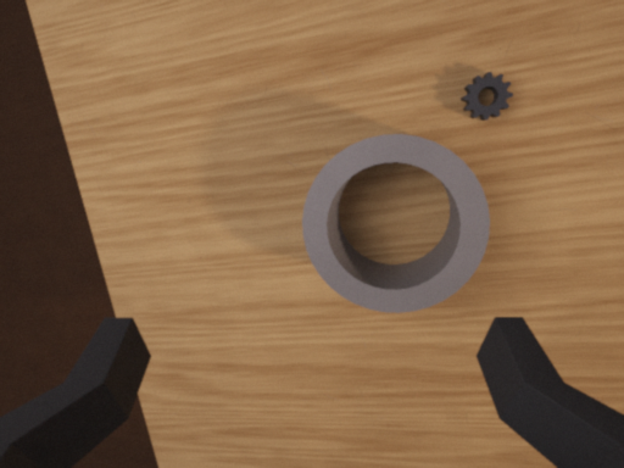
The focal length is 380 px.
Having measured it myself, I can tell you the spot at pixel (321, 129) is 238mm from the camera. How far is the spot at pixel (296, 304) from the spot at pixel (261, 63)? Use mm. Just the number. 159
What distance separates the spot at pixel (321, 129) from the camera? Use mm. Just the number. 238
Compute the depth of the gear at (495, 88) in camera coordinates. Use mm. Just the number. 203
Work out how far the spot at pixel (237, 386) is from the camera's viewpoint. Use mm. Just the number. 300
